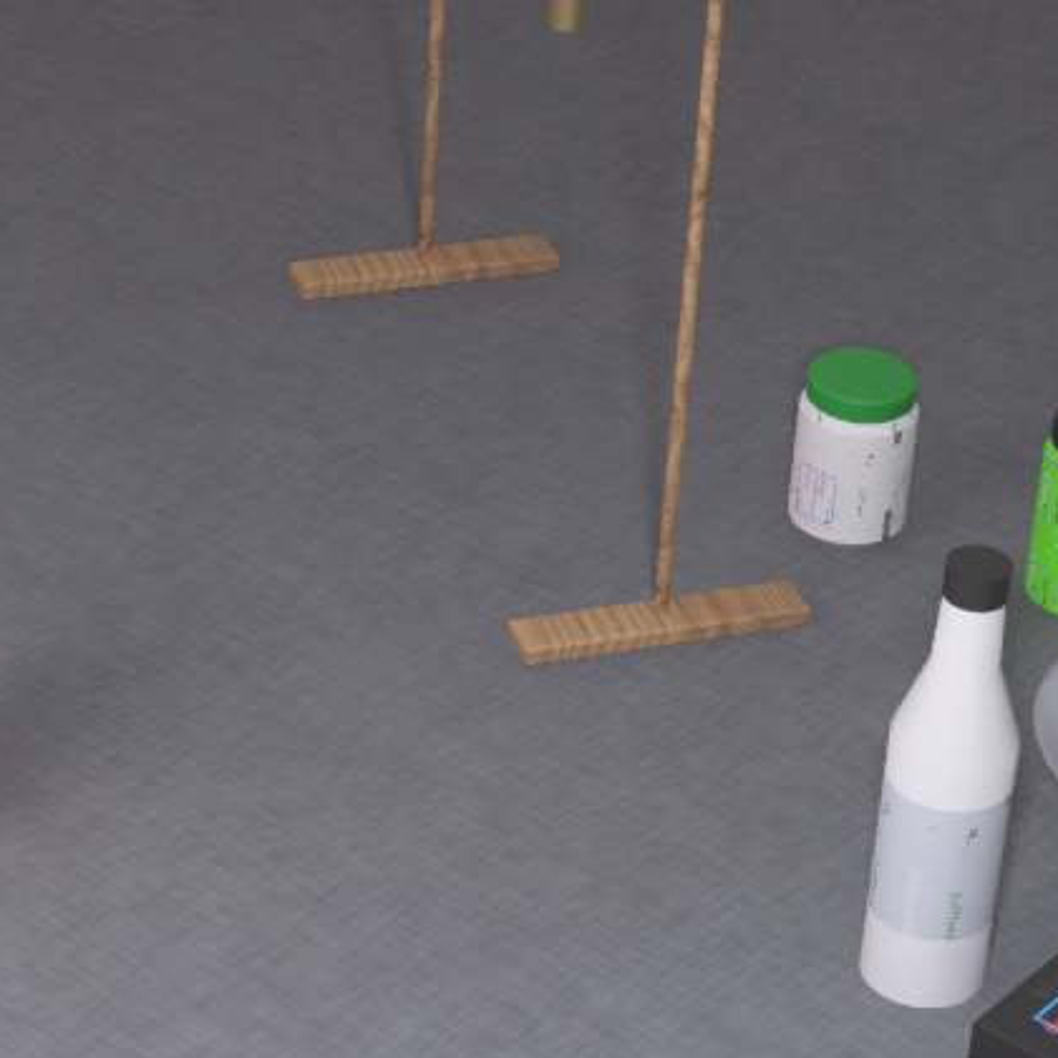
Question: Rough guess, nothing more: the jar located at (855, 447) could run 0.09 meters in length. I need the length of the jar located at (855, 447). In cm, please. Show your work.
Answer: Depth: about 236.8 cm
Endpoints: (843, 546), (865, 348)
Apparent size = sqrt((865 - 843)^2 + (546 - 348)^2) = 199 px
Focal length: about 4360 px
Physical size = depth * apparent size / focal length = 236.8 * 199 / 4360 = 10.8 cm
